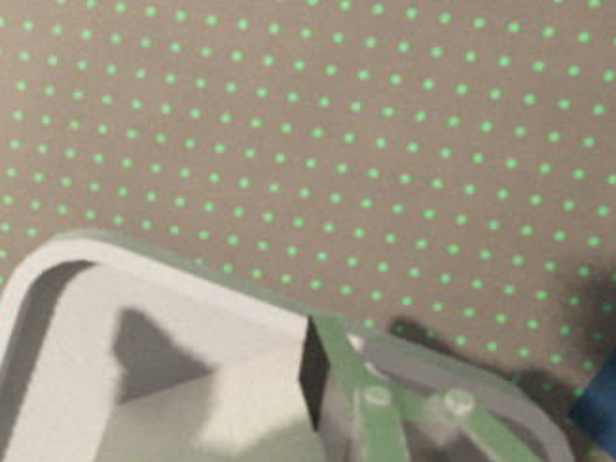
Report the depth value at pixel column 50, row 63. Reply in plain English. Seen from the camera, pixel column 50, row 63 lies at a depth of 186 millimeters.
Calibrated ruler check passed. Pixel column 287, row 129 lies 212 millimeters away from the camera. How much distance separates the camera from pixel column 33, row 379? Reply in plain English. Along the camera's viewing axis, pixel column 33, row 379 is 214 millimeters out.
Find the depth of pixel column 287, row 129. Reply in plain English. Seen from the camera, pixel column 287, row 129 lies at a depth of 212 millimeters.
